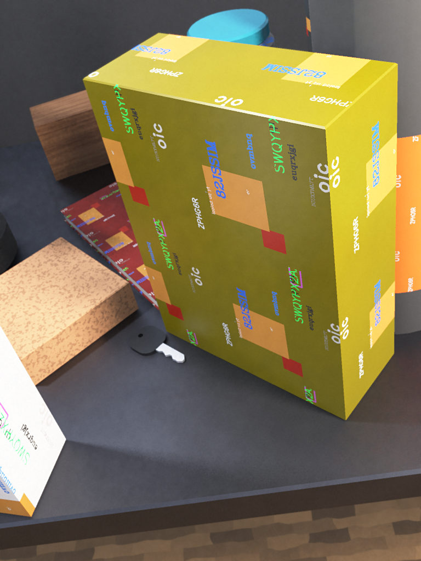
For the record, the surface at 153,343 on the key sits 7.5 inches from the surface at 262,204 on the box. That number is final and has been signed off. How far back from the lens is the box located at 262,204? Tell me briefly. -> Depth: 12.4 inches.
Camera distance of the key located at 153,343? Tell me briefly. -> It's 18.6 inches away.
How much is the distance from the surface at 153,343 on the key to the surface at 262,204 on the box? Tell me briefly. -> It's 7.5 inches, as stated.
